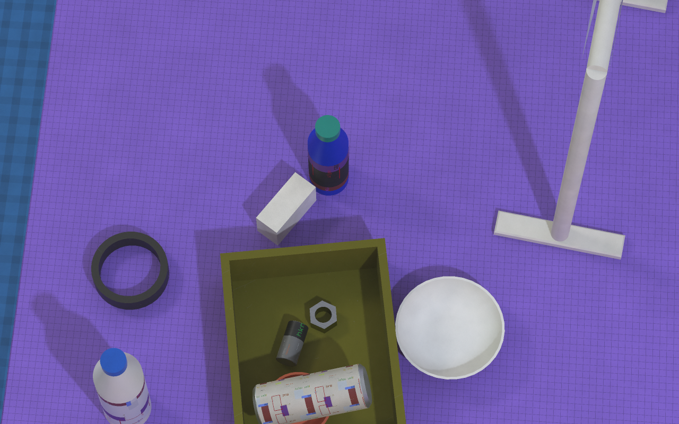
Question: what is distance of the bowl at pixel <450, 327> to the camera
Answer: Approximately 2.79m.

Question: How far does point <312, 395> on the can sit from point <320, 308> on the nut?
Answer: Approximately 0.16m.

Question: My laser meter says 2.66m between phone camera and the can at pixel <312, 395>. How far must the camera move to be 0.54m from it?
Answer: It works out to 2.12m.

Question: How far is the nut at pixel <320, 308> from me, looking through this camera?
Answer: The depth is 2.79m.

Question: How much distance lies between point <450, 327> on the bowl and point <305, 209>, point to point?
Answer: 0.24m

